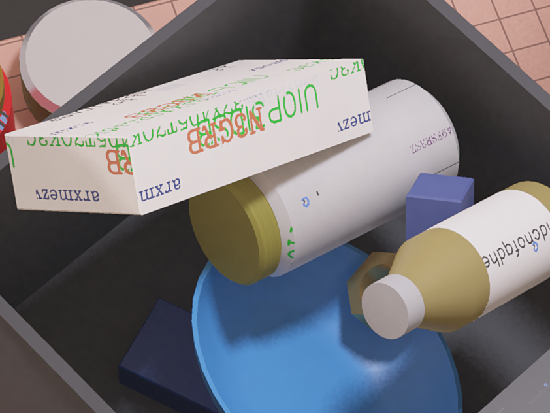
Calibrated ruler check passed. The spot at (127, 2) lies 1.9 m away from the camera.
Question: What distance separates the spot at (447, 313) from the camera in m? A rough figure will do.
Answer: 1.1

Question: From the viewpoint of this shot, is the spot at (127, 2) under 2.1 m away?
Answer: yes

